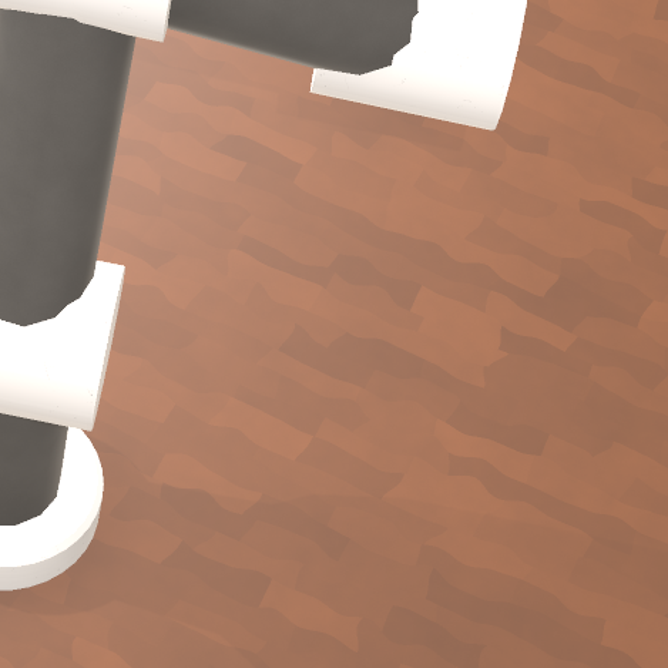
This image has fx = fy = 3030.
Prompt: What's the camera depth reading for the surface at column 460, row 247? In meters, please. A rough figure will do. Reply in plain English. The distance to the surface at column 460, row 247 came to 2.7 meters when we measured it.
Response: The surface at column 460, row 247 sits 2.7 meters from the camera.

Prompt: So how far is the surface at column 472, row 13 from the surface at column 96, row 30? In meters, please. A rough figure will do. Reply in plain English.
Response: The 3D distance between the surface at column 472, row 13 and the surface at column 96, row 30 comes to 0.3 meters.

